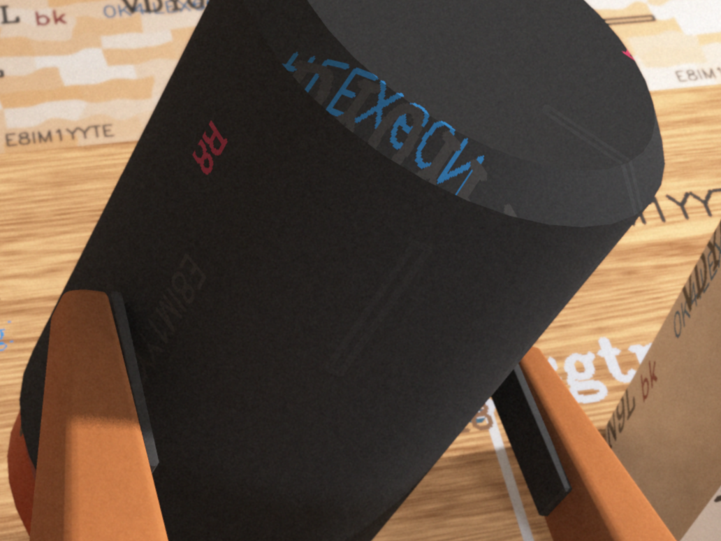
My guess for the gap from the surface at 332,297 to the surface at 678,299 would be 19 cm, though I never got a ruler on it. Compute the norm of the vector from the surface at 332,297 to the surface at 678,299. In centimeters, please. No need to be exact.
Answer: 22
